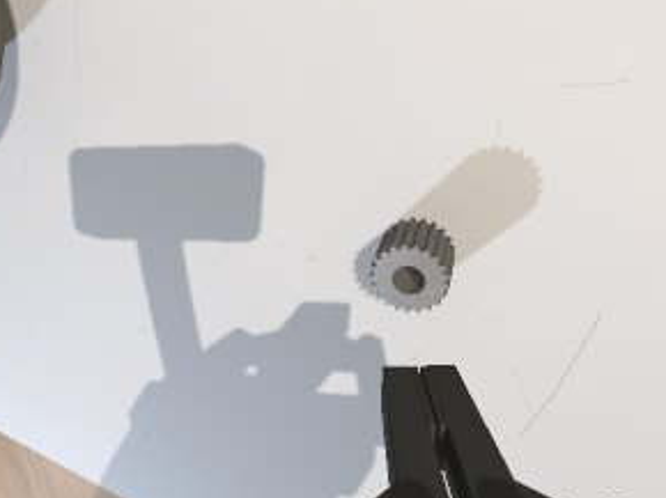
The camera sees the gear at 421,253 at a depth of 195 mm.
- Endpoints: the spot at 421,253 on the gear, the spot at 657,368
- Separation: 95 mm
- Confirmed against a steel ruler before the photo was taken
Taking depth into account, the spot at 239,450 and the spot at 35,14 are 211 mm apart.
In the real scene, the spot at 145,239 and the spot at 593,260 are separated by 168 mm, point to point.
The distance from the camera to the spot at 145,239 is 244 mm.
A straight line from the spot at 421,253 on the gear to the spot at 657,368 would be 95 mm long.
